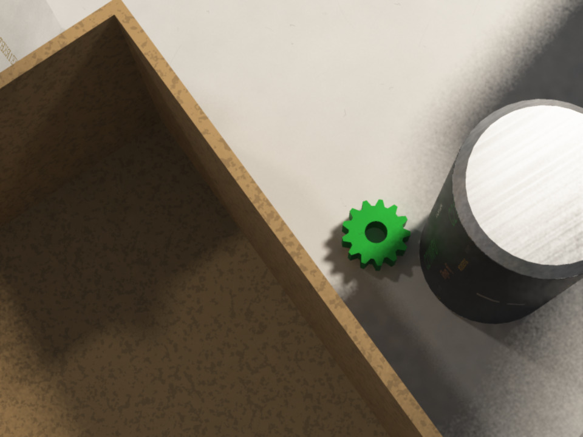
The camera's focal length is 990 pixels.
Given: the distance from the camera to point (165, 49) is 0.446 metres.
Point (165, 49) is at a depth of 0.446 metres.
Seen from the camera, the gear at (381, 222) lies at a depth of 0.412 metres.
